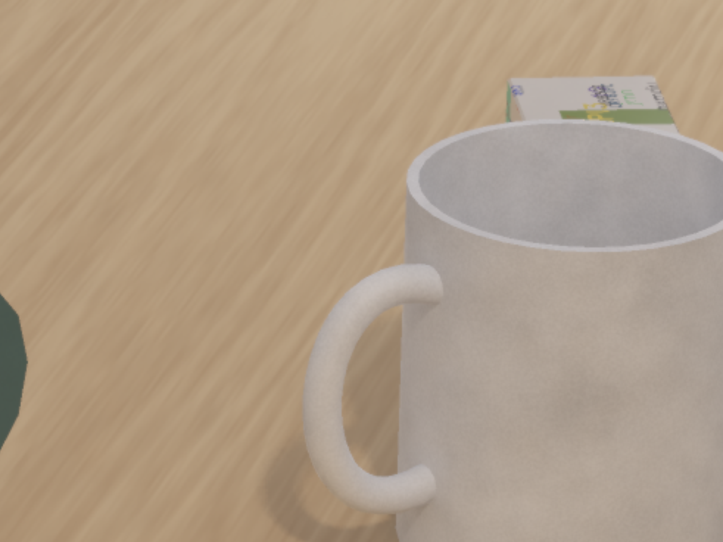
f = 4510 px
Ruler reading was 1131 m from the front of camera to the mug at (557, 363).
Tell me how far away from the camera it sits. 1131 m can't be right. It looks like about 1131 millimetres.
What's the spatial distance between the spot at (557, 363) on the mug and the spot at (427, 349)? 39 millimetres
